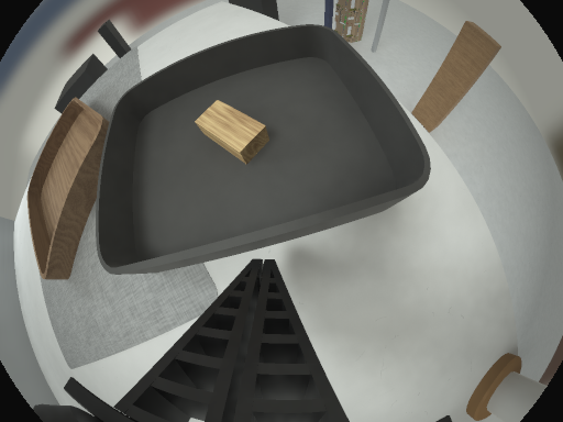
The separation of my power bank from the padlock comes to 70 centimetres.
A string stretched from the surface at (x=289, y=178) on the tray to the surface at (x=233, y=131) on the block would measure 5 centimetres.
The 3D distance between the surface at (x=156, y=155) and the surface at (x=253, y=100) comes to 10 centimetres.
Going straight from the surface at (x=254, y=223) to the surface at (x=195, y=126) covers 11 centimetres.
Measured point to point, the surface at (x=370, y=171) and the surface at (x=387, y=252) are 6 centimetres apart.
